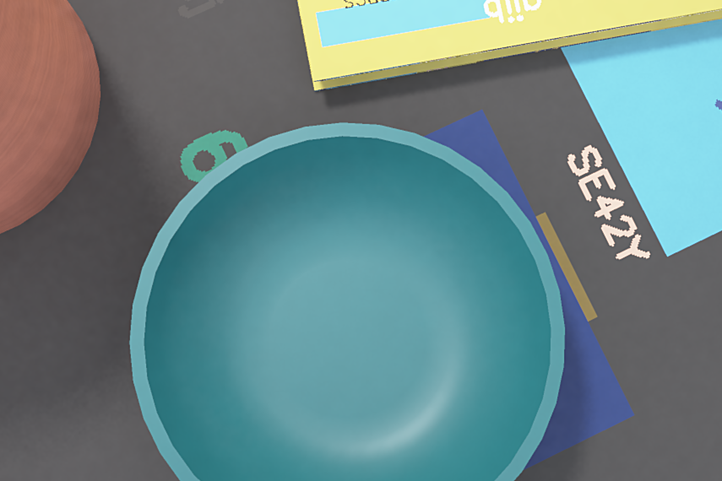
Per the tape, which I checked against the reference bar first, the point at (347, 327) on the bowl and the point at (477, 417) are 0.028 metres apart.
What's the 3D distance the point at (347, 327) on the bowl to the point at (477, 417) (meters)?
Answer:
0.028
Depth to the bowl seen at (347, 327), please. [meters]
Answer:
0.188
